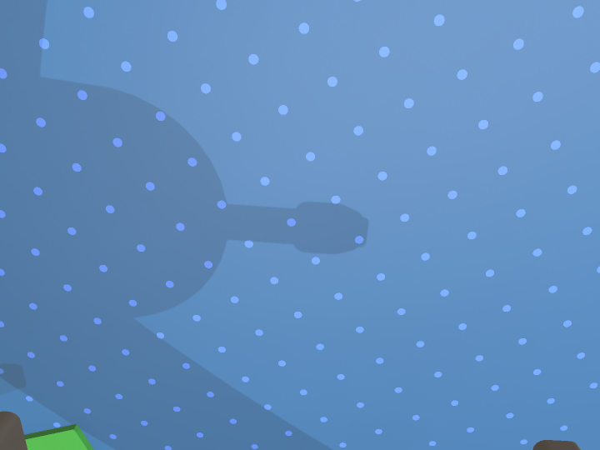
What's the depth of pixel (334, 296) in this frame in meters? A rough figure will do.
roughly 0.17 m
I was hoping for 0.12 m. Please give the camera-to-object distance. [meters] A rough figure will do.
roughly 0.17 m
